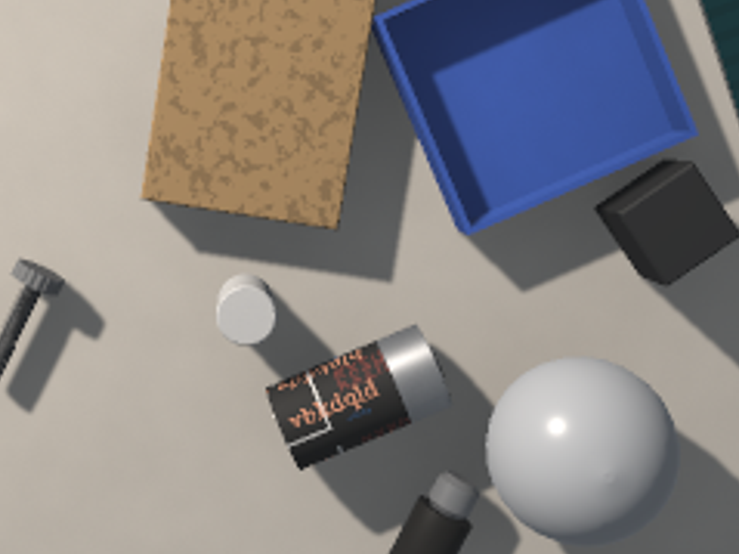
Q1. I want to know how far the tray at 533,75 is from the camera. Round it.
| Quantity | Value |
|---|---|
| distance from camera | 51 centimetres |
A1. No need to estimate: it's 51 centimetres.

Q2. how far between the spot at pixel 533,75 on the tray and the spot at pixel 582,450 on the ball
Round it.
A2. I get 15 centimetres.

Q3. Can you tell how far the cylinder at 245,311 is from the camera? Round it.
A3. It's 47 centimetres away.

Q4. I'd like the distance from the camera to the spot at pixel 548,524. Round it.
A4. 48 centimetres.

